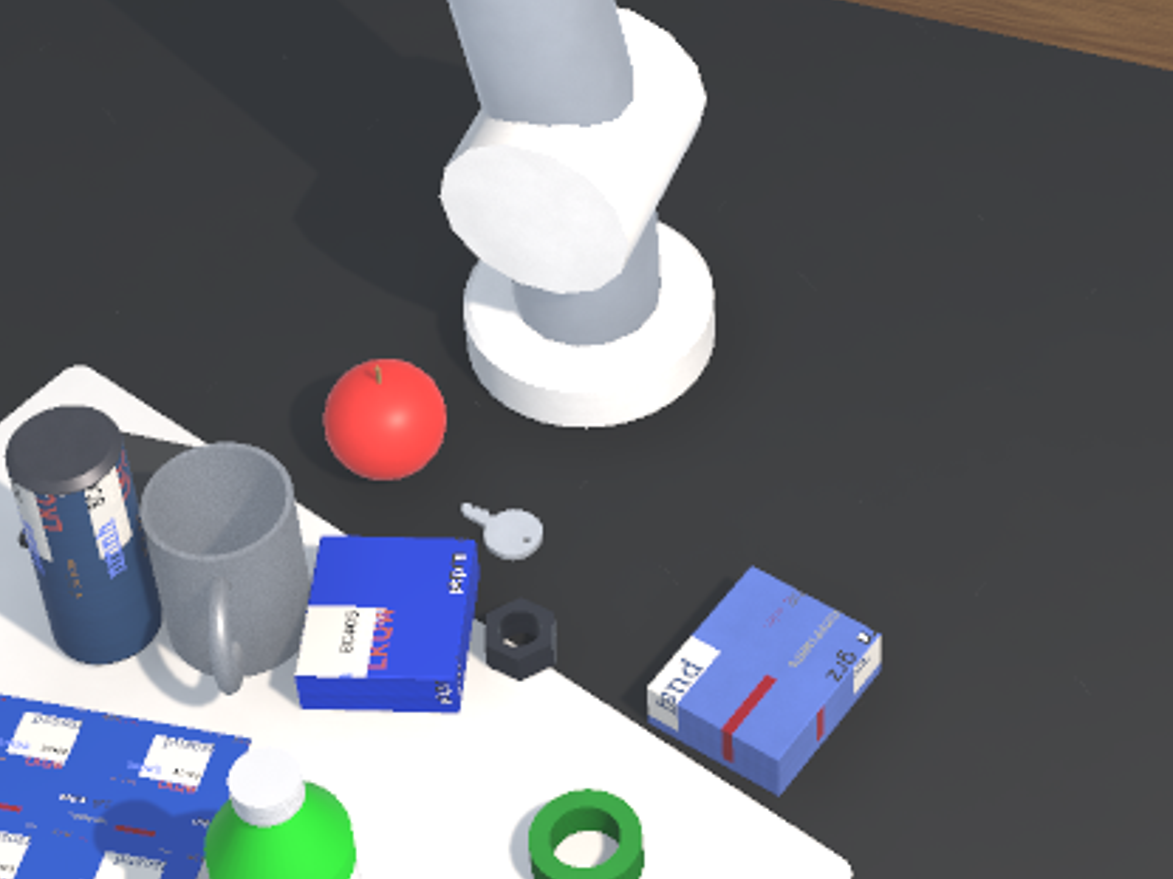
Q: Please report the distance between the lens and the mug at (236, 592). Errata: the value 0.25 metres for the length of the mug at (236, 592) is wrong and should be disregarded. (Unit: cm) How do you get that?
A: True size ≈ 11.0 cm
Edge pixels: (203, 445), (256, 674)
Size in pixels = √((256 − 203)² + (674 − 445)²) = 235 px
Focal length ≈ 3360 px
Depth = focal length × true size / size in pixels = 3360 × 11.0 / 235 = 157.3 cm
